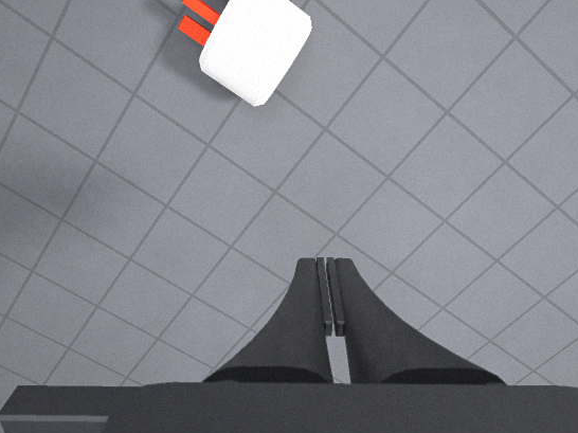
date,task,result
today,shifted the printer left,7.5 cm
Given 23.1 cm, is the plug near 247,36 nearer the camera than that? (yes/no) yes
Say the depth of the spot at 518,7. around 20 cm
